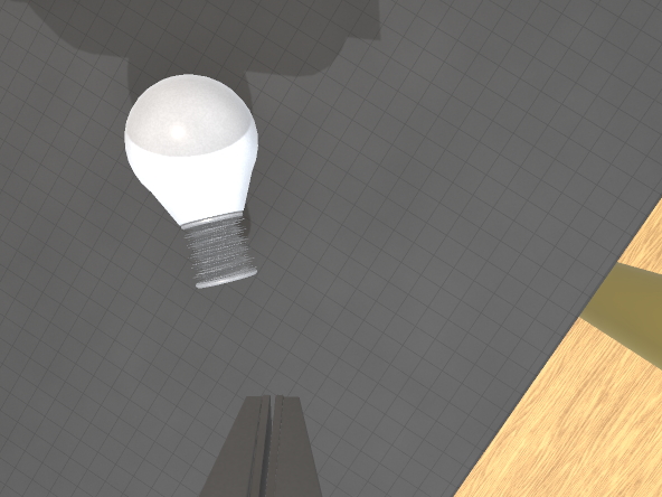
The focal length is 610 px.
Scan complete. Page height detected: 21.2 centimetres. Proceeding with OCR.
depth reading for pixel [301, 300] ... 26.9 centimetres
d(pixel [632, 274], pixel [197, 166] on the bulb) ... 59.7 centimetres
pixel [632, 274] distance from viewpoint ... 67.4 centimetres
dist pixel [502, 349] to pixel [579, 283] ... 4.3 centimetres
